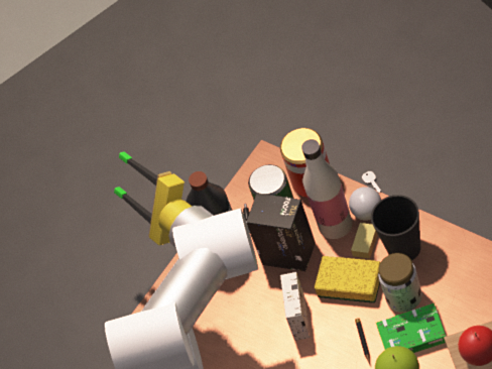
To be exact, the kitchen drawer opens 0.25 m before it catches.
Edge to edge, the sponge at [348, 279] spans 0.07 m.
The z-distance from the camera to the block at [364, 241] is 3.94 m.
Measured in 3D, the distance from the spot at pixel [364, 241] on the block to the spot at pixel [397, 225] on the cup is 0.06 m.
